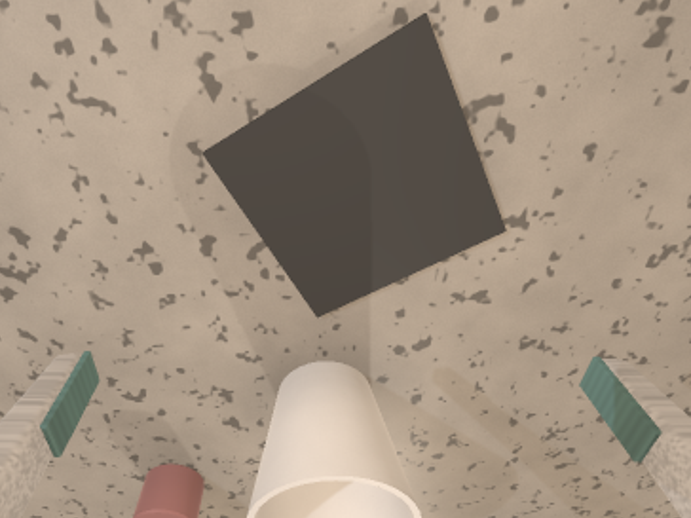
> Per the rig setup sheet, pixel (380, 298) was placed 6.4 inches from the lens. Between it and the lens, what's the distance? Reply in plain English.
6.4 inches from the camera.
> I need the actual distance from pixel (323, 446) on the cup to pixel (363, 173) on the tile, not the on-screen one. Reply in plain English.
3.3 inches
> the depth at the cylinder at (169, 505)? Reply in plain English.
The depth is 7.2 inches.
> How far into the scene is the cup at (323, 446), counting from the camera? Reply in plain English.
It's 5.2 inches away.
